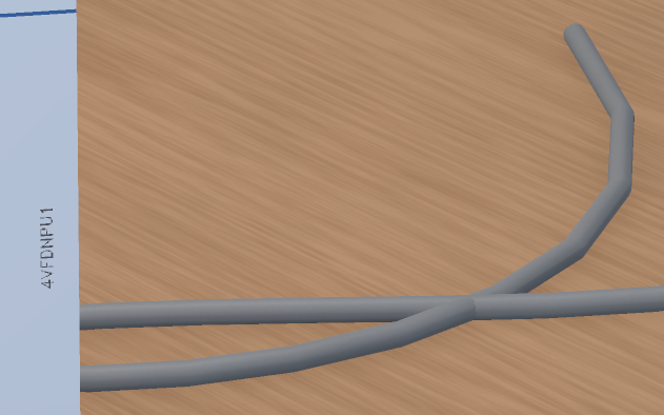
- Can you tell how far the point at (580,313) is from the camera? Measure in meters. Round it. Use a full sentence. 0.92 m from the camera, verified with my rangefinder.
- In camera coordinates, the point at (580,313) has a depth of 0.92 m.
